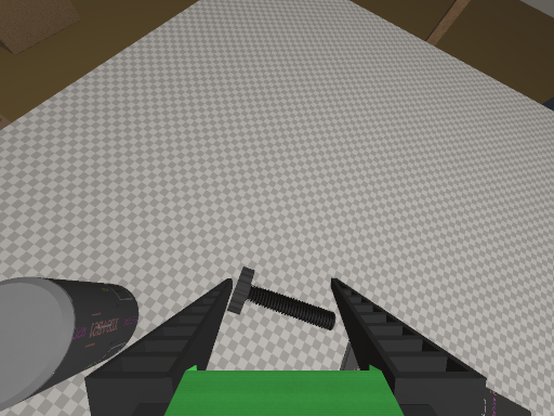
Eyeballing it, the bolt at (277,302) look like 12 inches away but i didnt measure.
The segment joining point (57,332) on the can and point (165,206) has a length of 7 inches.
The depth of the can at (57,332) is 5 inches.
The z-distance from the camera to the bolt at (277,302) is 9 inches.
